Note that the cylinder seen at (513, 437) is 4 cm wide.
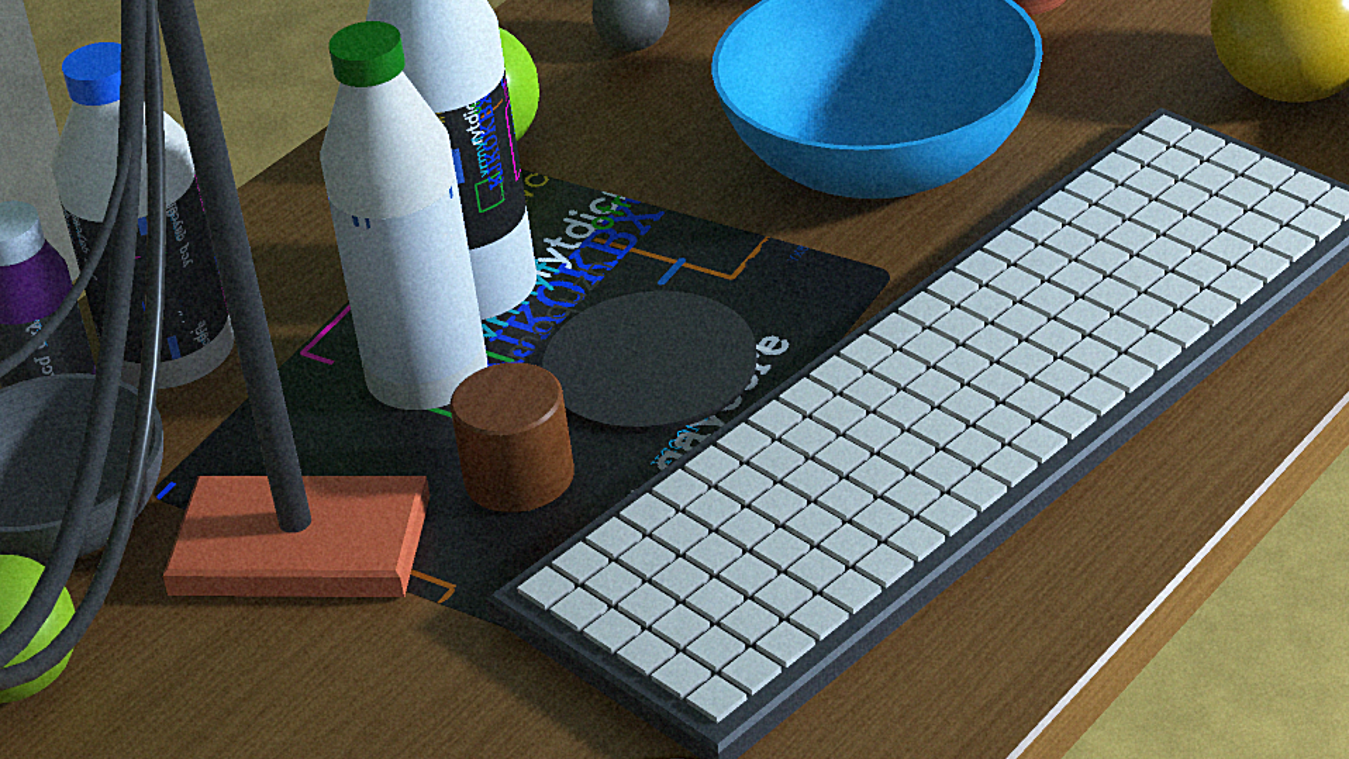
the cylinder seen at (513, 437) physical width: 4 cm
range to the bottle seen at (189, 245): 113 cm
